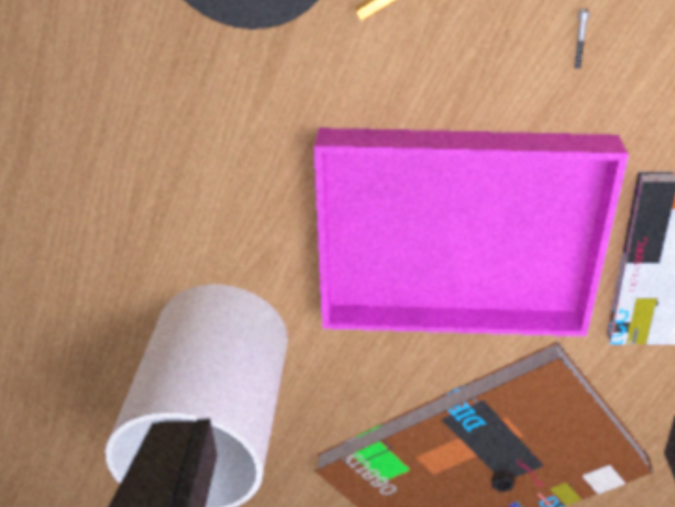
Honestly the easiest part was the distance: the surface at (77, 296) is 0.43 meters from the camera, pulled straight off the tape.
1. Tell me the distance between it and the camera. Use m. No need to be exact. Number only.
0.43
